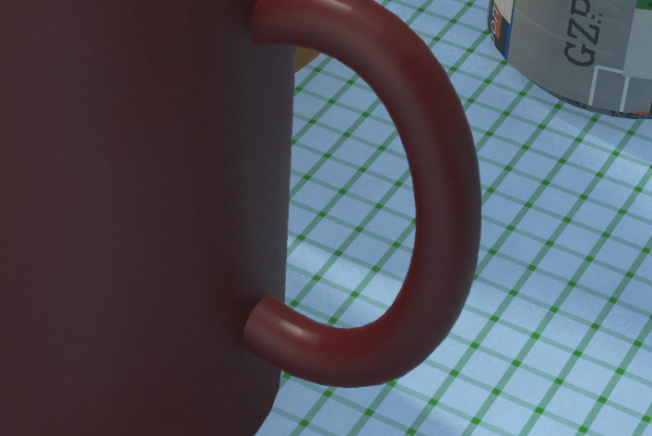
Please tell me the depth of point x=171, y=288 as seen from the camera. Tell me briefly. Somewhere near 276 millimetres.
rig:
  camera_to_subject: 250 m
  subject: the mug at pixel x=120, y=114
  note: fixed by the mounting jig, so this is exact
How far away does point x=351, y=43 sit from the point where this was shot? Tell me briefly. Looks like 248 millimetres.
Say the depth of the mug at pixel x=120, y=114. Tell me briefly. I think there's been a mix-up: it looks like 250 millimetres, not 250 m.
